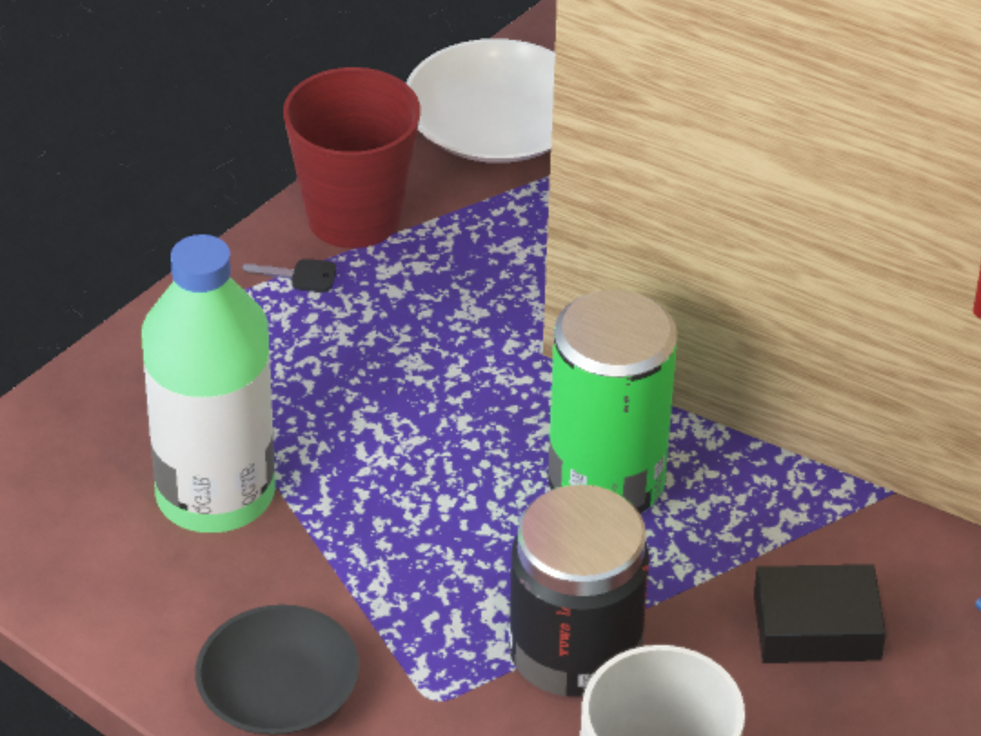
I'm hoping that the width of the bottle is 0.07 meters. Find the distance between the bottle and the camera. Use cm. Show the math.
True size ~ 6.4 cm
Opposite edges: (146, 386), (270, 380)
Apparent size = sqrt((270 - 146)**2 + (386 - 380)**2) = 124 px
Focal length ~ 2800 px
Depth = focal length * true size / apparent size = 2800 * 6.4 / 124 = 144.5 cm
